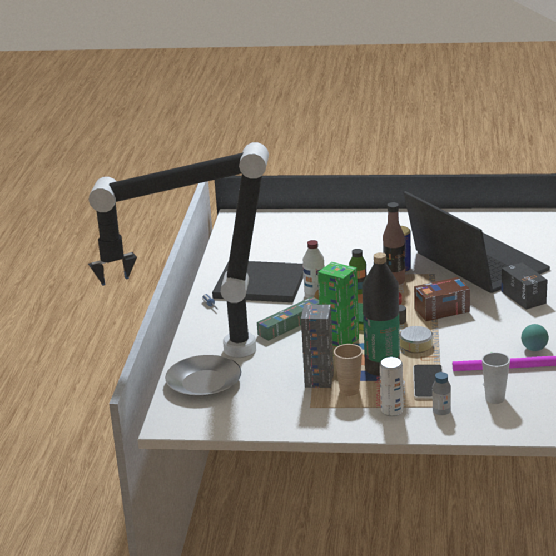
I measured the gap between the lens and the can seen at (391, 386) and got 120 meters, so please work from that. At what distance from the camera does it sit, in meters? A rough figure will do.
That 120 meters doesn't fit this picture. I'd estimate 3.1 meters.
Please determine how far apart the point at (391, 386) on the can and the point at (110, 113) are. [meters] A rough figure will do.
4.2 meters
